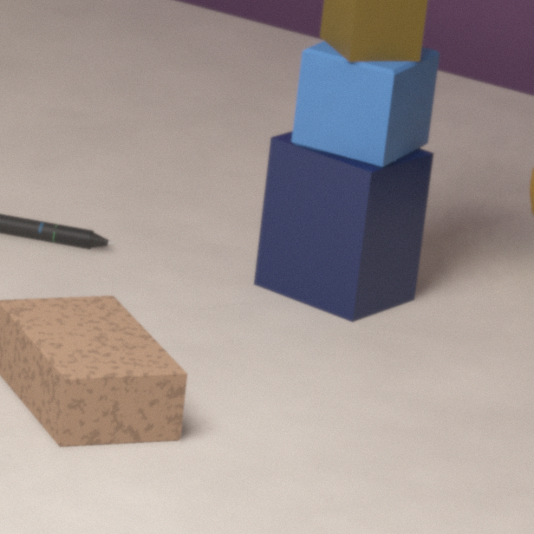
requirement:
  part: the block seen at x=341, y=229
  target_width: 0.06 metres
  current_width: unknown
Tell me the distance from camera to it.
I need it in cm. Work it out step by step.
True span ≈ 6.7 cm
Edges: (261, 218), (421, 239)
Apparent span = √((421 - 261)² + (239 - 218)²) = 161 px
Focal length ≈ 3820 px
Distance = focal length · true span / apparent span = 3820 · 6.7 / 161 = 159.0 cm
